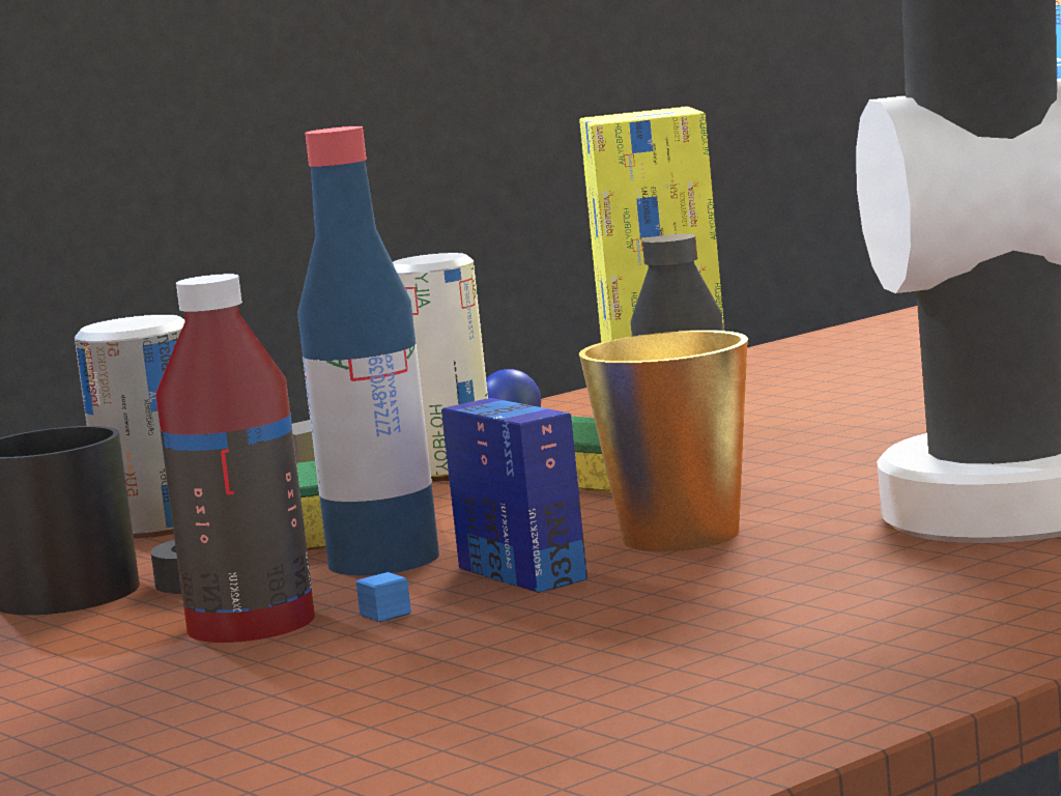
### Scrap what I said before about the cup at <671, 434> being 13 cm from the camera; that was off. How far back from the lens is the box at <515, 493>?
about 120 cm

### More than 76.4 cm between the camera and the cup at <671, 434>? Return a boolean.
true

